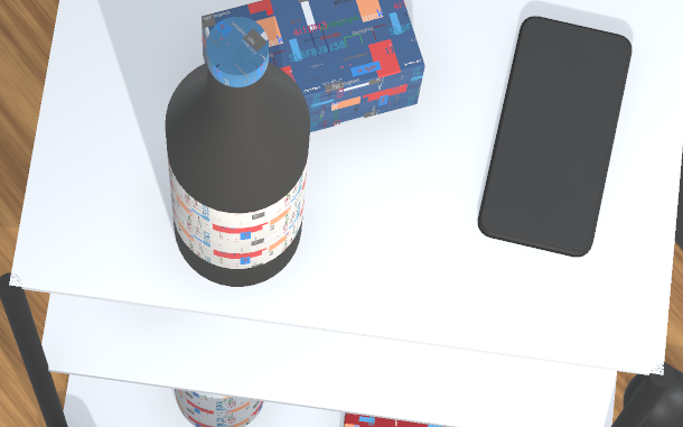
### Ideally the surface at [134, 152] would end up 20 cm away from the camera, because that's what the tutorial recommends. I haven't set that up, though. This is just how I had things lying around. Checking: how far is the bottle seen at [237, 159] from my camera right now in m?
1.24

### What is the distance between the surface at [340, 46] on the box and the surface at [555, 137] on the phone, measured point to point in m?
0.15

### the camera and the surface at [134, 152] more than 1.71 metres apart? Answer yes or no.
no

